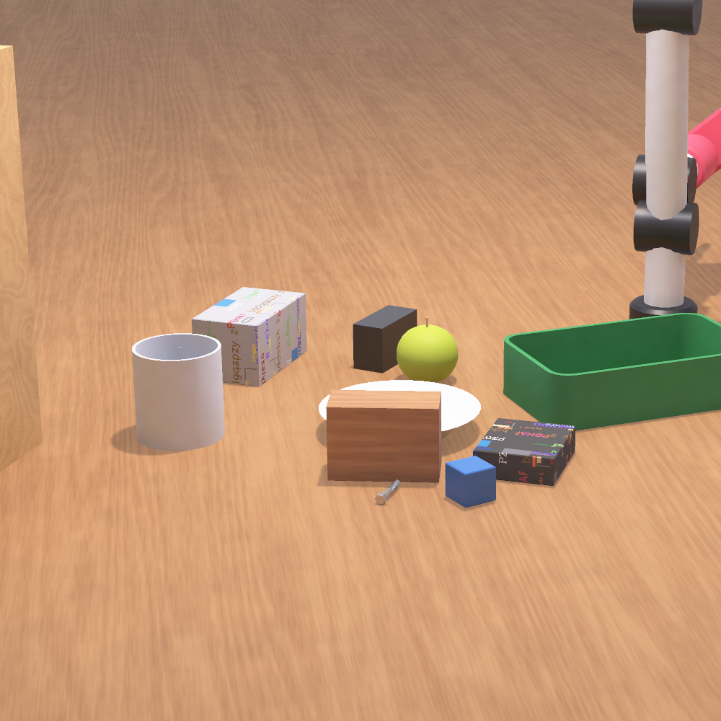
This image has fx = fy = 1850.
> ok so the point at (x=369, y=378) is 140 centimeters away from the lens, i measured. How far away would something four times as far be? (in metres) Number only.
5.6
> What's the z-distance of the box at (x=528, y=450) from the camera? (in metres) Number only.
1.2
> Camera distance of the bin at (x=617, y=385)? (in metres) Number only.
1.29
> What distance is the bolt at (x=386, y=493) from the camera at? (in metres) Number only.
1.17
